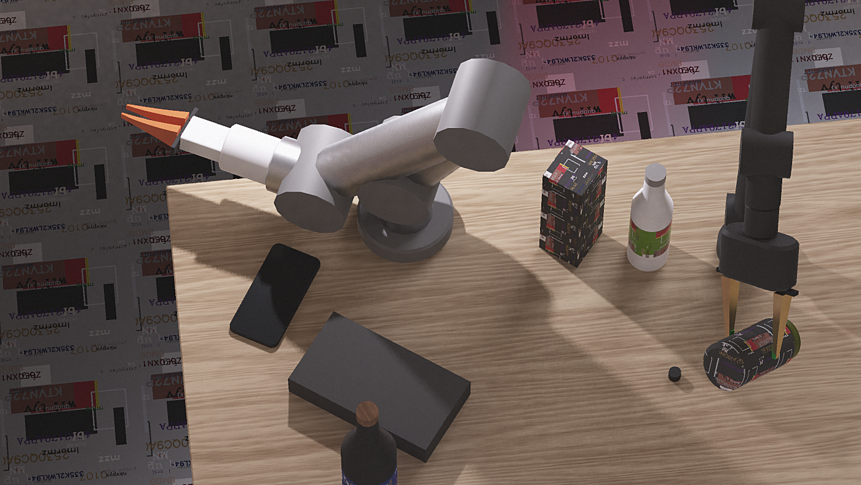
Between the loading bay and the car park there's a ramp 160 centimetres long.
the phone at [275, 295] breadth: 8 centimetres
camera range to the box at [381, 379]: 532 centimetres
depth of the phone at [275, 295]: 542 centimetres
